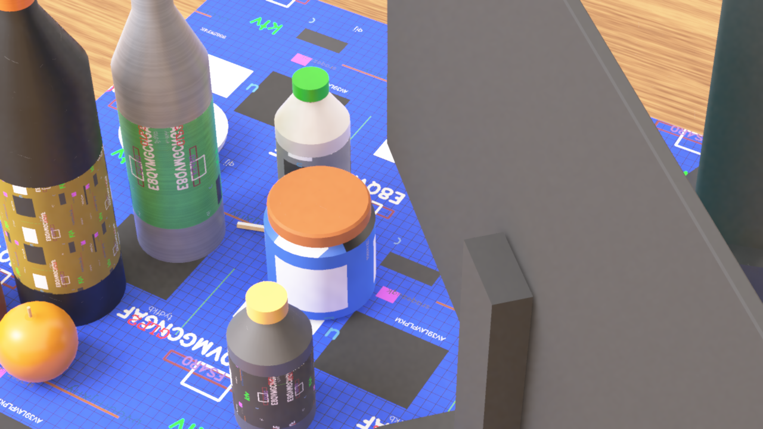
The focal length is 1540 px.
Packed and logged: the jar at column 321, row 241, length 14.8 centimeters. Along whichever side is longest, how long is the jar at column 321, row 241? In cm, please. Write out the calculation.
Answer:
Physical size = 14.8 cm (your figure)
So the length is 14.8 cm.
